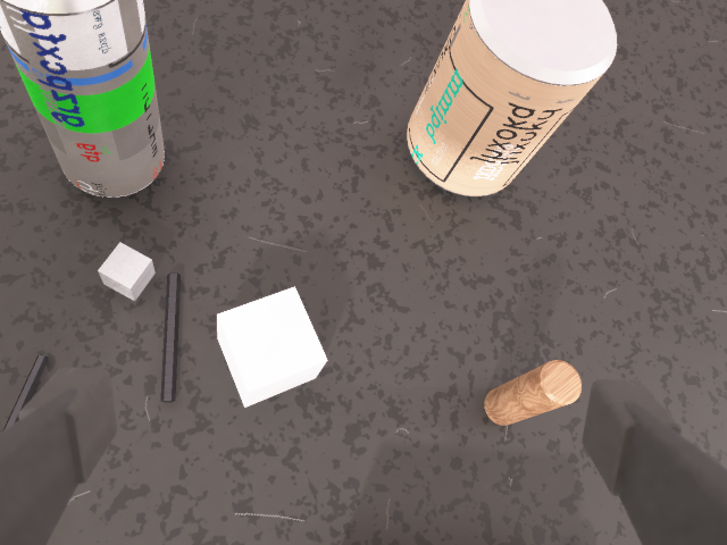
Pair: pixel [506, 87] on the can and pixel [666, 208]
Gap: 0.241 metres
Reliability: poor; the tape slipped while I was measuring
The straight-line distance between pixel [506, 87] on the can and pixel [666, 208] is 0.182 metres.
